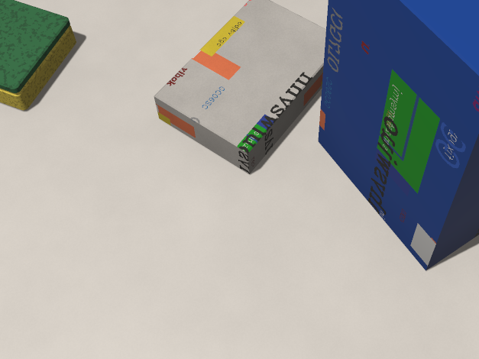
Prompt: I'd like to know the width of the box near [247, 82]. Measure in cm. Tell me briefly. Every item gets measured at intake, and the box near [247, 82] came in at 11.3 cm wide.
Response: 11.3 cm

